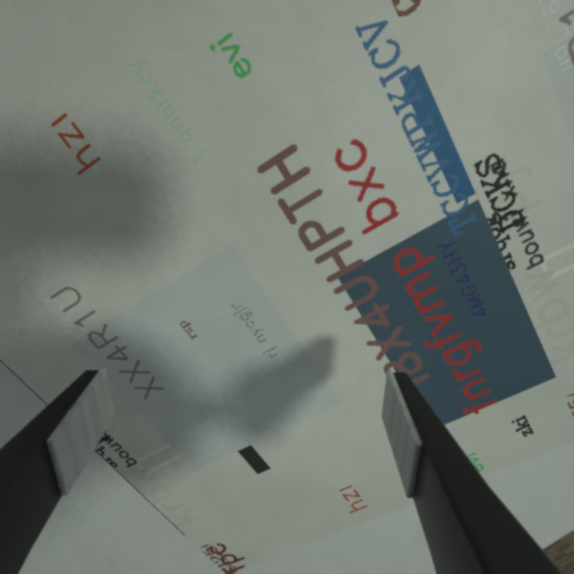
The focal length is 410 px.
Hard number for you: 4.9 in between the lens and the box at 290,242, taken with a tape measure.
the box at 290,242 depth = 4.9 in
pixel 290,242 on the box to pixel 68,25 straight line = 3.2 in
